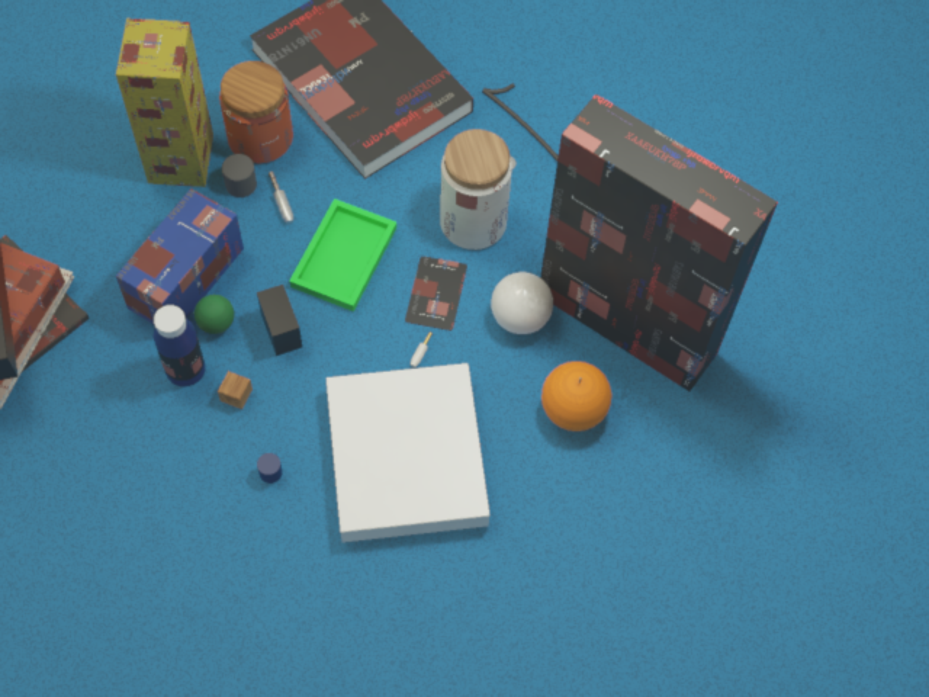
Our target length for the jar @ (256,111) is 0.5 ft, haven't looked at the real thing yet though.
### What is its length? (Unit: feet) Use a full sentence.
The overall length of the jar @ (256,111) works out to 0.4 ft.

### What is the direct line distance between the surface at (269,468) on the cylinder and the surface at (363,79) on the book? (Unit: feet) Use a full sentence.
The direct distance between the surface at (269,468) on the cylinder and the surface at (363,79) on the book works out to 1.6 ft.

